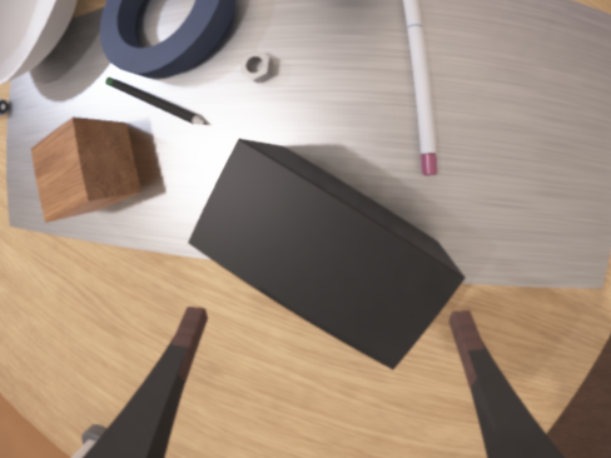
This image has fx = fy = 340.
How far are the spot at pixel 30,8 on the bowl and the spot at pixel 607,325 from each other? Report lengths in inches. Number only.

26.1

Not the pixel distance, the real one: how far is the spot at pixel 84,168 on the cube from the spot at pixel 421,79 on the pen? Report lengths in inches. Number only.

8.9

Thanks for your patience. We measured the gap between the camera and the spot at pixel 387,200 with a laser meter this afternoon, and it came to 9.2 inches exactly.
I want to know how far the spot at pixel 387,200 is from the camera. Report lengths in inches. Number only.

9.2

